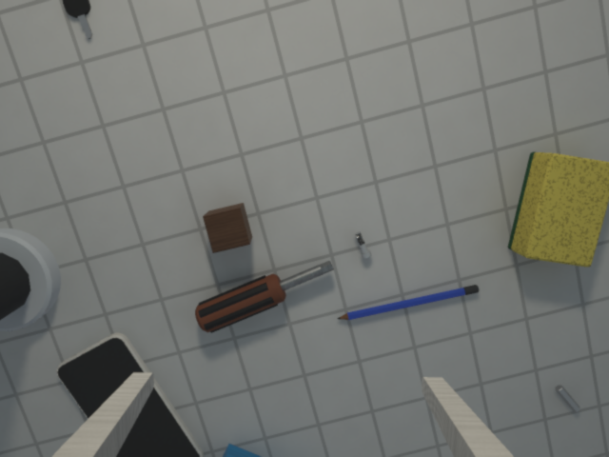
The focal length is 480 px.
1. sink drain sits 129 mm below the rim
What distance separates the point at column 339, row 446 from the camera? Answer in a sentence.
The point at column 339, row 446 has a depth from the camera of 477 mm.
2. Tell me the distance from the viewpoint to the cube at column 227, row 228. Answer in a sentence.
The scene depth at the cube at column 227, row 228 is 400 mm.
